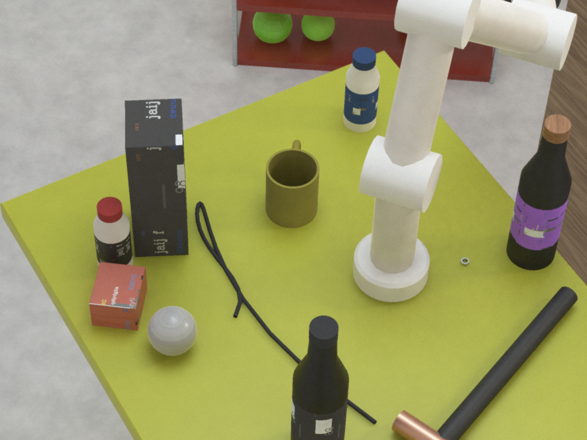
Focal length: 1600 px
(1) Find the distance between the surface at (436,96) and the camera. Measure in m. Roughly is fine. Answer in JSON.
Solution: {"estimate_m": 1.8}
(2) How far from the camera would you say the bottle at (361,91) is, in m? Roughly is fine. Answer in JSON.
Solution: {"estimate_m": 2.1}
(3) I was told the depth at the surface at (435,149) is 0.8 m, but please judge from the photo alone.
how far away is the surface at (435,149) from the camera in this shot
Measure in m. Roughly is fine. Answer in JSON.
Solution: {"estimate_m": 2.1}
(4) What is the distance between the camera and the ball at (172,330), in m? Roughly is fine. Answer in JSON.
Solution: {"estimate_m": 1.8}
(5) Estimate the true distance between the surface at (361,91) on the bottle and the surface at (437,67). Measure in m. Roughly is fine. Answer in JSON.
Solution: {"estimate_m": 0.3}
